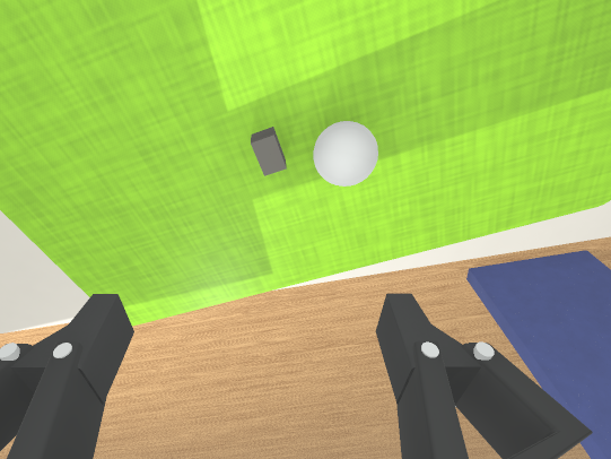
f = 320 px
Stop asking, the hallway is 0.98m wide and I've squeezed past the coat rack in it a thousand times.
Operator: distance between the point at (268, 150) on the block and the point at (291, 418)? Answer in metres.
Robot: 2.484
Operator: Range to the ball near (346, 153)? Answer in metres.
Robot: 0.231
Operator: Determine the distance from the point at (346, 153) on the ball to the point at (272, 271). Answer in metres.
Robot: 0.174
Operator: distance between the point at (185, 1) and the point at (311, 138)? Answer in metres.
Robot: 0.128
